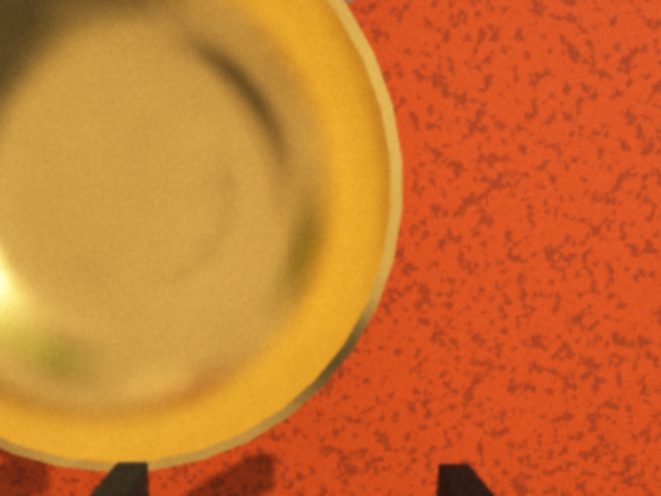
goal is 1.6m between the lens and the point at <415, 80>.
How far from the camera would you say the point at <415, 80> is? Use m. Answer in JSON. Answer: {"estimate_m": 0.177}
